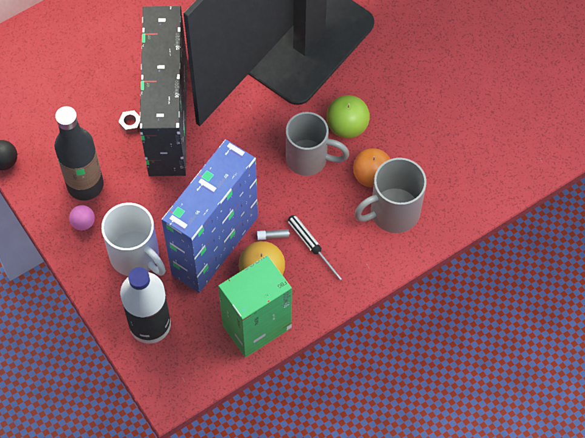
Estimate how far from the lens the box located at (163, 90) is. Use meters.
Approximately 2.29 meters.
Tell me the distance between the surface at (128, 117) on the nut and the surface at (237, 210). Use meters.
Approximately 0.31 meters.
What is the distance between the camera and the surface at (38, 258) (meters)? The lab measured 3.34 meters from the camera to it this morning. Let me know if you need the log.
3.34 meters.
